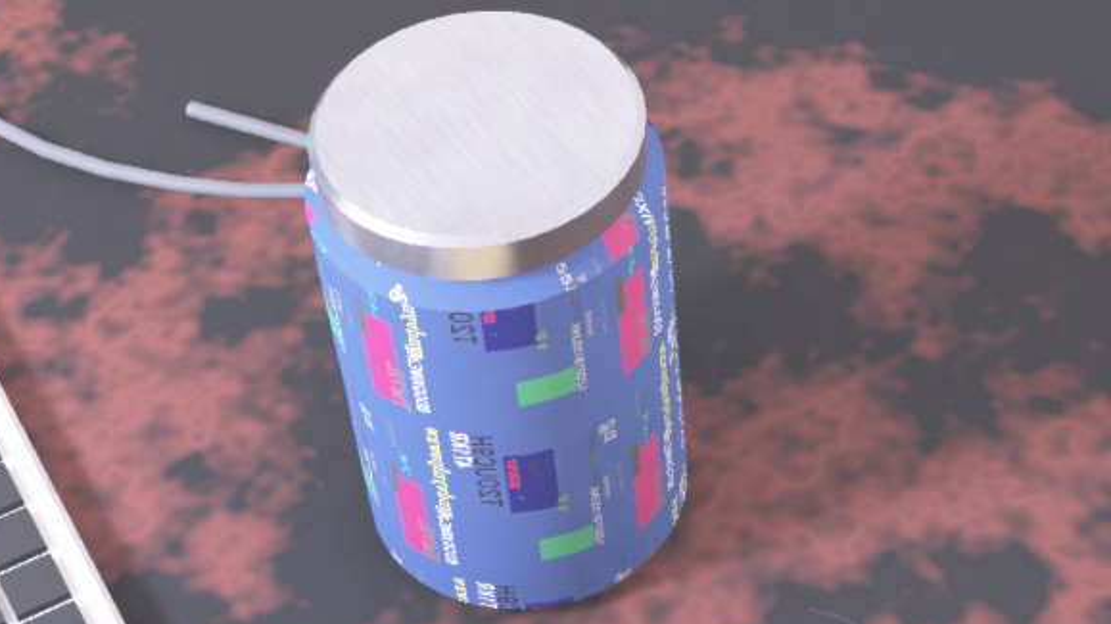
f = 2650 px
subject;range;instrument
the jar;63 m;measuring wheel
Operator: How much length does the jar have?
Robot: It measures roughly 16.1 cm.
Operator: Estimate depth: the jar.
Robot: Roughly 62.7 cm. The 63 m figure must have the wrong number or unit.
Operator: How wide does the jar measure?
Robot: roughly 8.7 cm
